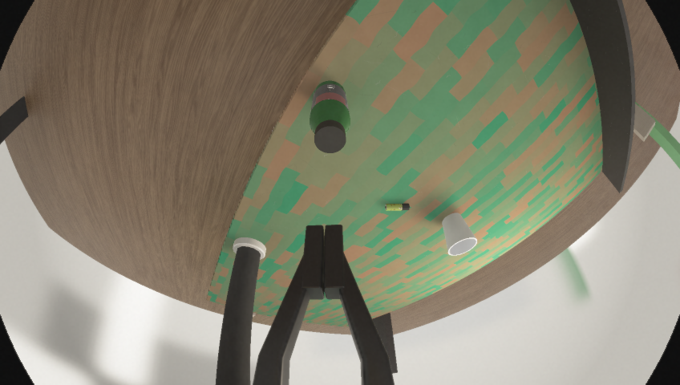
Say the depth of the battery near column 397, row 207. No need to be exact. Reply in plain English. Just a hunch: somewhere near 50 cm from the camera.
Along the camera's viewing axis, the battery near column 397, row 207 is 45 cm out.

